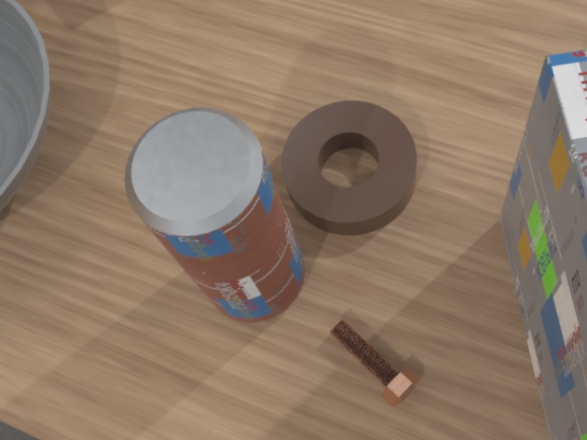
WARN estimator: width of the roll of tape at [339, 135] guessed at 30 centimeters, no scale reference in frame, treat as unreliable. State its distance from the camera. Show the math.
Actual size ~ 7.0 cm
Opposite edges: (281, 168), (416, 168)
Size in pixels = 416 - 281 = 135 px
Focal length ~ 770 px
Distance = focal length * actual size / size in pixels = 770 * 7.0 / 135 = 39.9 cm
